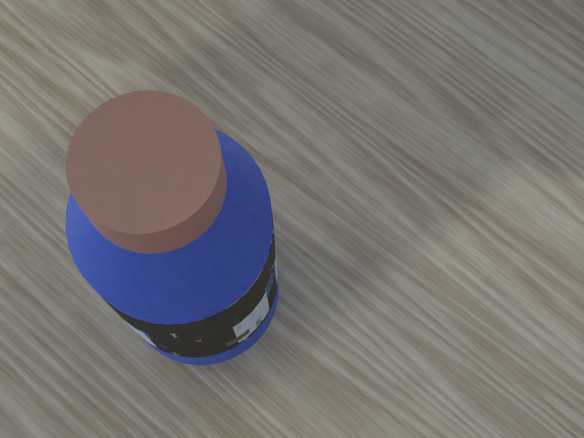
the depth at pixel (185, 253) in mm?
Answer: ~166 mm
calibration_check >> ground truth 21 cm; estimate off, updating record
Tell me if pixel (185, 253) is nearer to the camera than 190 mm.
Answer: no
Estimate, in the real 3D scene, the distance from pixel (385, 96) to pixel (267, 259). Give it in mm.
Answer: ~131 mm
